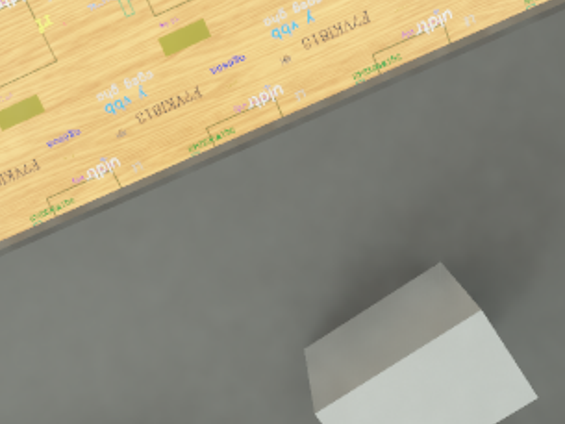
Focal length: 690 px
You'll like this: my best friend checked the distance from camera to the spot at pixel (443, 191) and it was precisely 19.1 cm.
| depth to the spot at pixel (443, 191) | 19.1 cm |
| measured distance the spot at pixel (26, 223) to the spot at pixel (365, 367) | 75.1 cm |
